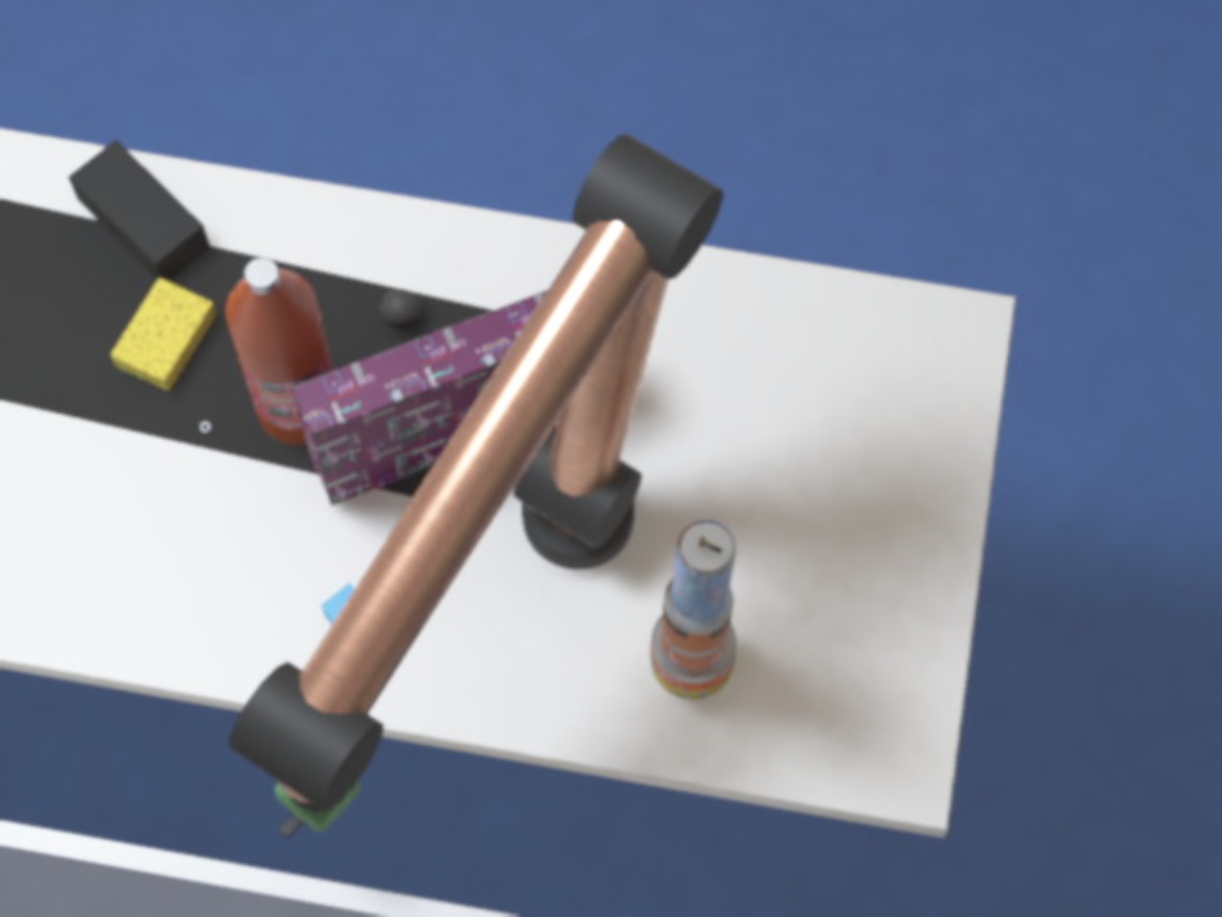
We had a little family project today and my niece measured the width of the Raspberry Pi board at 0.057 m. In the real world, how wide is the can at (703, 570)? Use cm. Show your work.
Distance from the camera: about 206.9 cm
Endpoints: (675, 566), (729, 575)
Span in the image = sqrt((729 - 675)^2 + (575 - 566)^2) = 55 px
Focal length: about 2340 px
True span = distance from the camera * span in the image / focal length = 206.9 * 55 / 2340 = 4.9 cm
